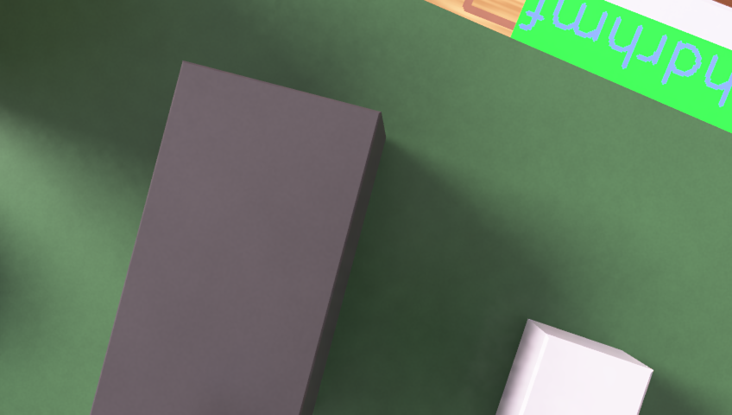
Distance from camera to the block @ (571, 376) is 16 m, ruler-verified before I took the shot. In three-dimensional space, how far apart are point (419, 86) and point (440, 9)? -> 2.2 cm.
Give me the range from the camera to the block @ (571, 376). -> Roughly 15.6 cm. The 16 m figure must have the wrong number or unit.
